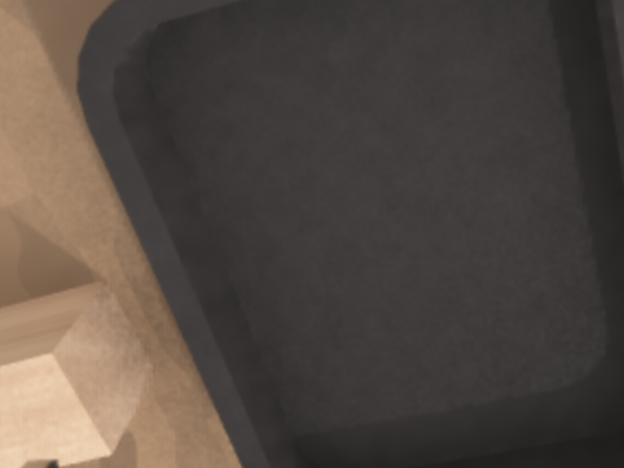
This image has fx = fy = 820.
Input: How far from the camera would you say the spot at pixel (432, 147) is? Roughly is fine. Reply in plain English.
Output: Approximately 6 inches.
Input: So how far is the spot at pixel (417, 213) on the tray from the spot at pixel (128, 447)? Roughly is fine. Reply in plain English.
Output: I'd say 4 inches.
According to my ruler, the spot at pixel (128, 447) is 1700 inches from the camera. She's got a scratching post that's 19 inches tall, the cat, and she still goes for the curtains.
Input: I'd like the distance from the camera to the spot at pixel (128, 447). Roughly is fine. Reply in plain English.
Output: That 1700 inches doesn't fit this picture. I'd estimate 7 inches.
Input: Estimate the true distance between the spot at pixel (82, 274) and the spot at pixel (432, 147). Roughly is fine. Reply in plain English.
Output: 3 inches
